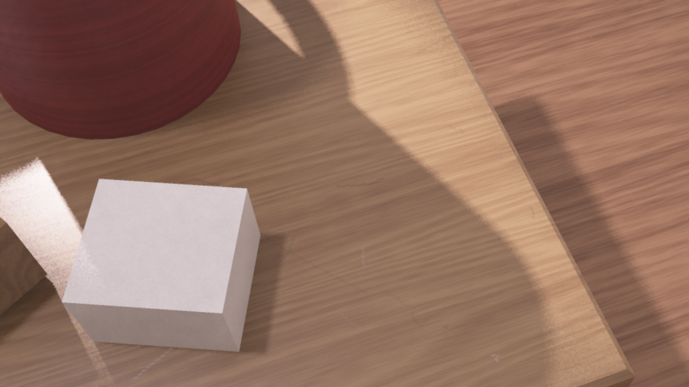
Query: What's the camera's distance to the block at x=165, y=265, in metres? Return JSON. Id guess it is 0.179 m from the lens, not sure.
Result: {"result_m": 0.202}
